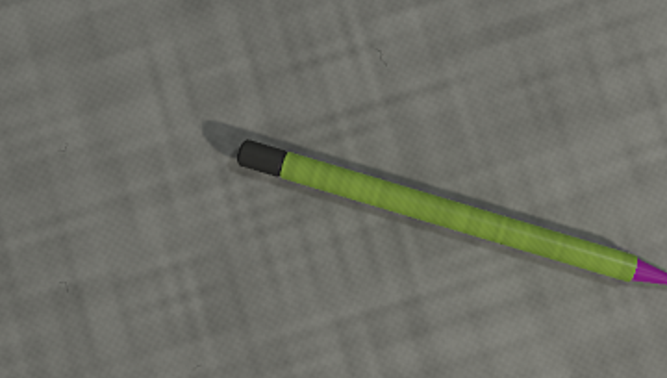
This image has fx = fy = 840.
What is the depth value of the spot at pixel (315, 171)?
Its depth is about 23.1cm.
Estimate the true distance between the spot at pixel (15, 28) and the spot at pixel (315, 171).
It comes to 9.7cm.
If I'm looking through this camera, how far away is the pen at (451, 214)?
The depth is 22.8cm.
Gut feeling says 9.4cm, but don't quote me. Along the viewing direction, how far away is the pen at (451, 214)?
I'd say 22.8cm.
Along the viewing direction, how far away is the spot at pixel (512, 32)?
Approximately 23.6cm.
